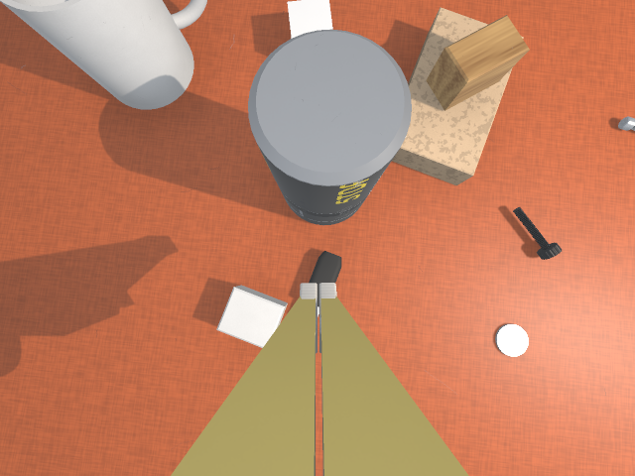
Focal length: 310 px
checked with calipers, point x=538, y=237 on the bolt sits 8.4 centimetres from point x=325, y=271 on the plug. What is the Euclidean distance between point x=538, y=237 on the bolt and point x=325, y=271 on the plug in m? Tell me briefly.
Using the given value, 0.084 m.
